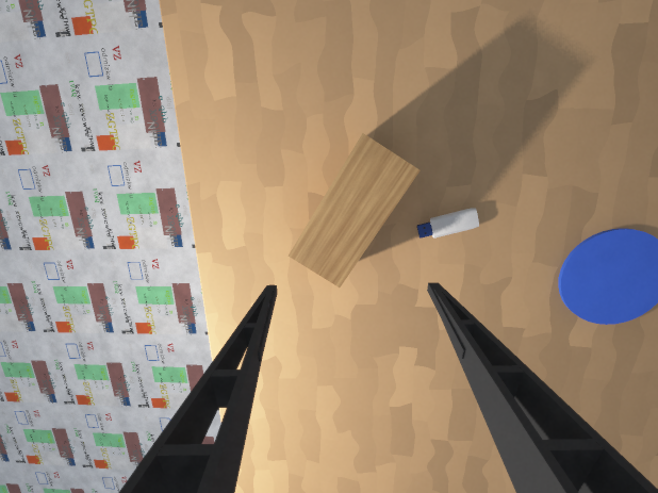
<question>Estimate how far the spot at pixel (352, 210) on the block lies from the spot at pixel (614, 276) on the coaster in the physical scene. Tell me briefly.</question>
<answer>approx 24.9 centimetres</answer>
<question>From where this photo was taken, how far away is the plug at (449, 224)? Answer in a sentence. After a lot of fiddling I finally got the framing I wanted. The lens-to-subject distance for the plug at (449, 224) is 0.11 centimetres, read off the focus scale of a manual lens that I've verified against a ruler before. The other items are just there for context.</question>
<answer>Roughly 28.9 centimetres. The 0.11 centimetres figure must have the wrong number or unit.</answer>
